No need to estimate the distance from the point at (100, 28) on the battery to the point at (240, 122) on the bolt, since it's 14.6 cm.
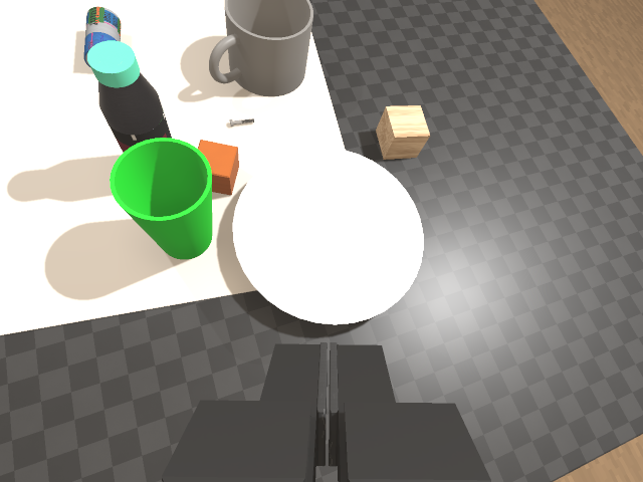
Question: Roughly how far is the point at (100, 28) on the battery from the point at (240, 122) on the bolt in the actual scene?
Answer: Straight line: 14.6 cm.

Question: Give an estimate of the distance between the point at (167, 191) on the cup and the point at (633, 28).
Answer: I get 229.2 cm.

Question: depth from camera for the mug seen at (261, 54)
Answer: 35 cm.

